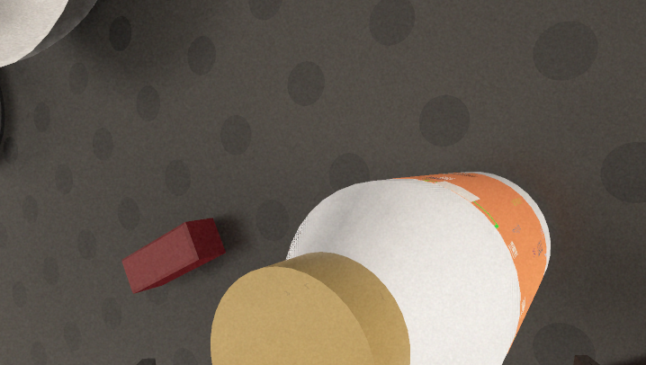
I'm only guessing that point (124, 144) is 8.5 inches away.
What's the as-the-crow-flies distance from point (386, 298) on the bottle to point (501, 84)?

4.8 inches.

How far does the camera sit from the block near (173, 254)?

8.9 inches.

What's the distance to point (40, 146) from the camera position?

12.4 inches.

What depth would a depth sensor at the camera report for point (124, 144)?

10.7 inches.

